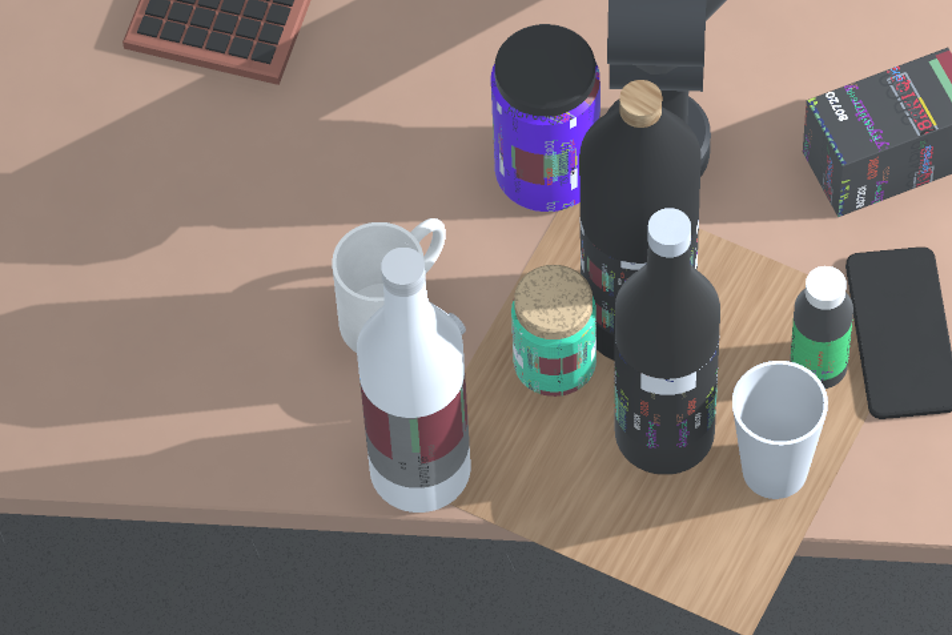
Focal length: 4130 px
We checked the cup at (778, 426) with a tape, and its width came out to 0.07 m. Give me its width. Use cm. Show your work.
Physical size: about 7.0 cm (your figure)
So the width is 7.0 cm.
